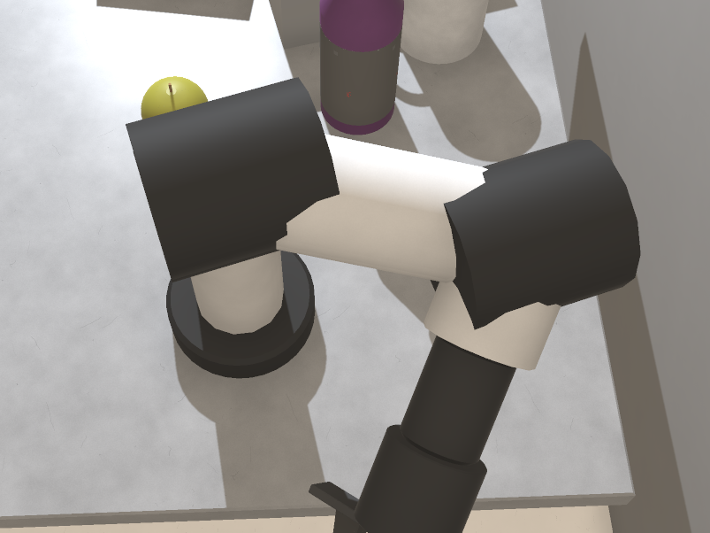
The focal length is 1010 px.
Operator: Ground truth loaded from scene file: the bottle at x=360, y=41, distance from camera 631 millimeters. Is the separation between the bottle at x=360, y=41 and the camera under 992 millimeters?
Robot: yes
